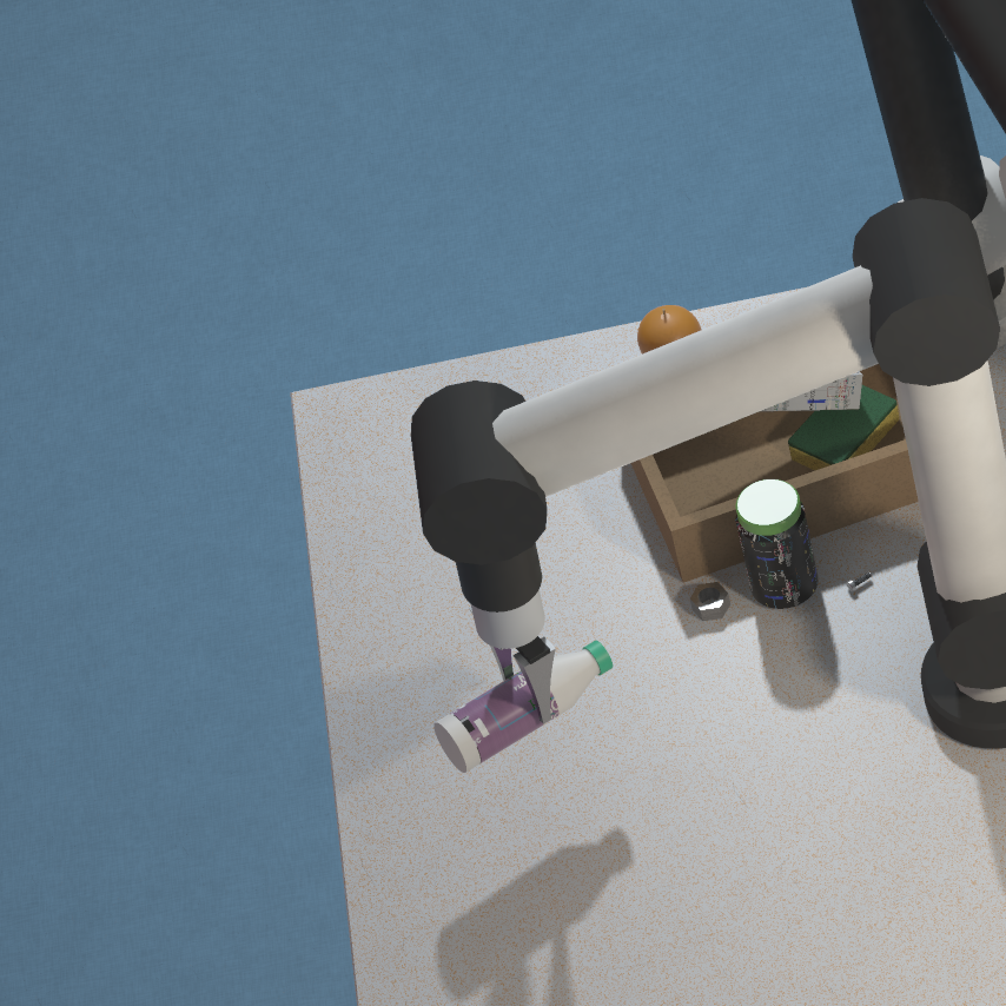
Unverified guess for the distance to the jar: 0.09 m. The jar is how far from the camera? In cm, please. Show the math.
Actual size: about 6.4 cm
Endpoints: (742, 550), (809, 537)
Size in pixels = sqrt((809 - 742)^2 + (550 - 537)^2) = 68 px
Focal length: about 4760 px
Distance from the camera = focal length * actual size / size in pixels = 4760 * 6.4 / 68 = 448.0 cm
